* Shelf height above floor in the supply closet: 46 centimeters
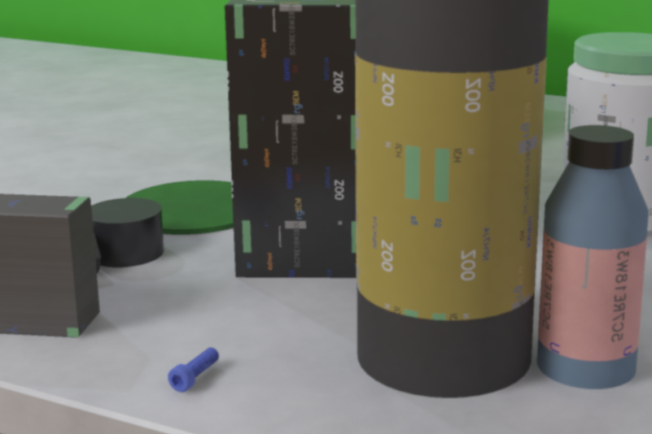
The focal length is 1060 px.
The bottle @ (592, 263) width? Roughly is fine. 5 centimeters.
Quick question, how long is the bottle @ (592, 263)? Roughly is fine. 12 centimeters.
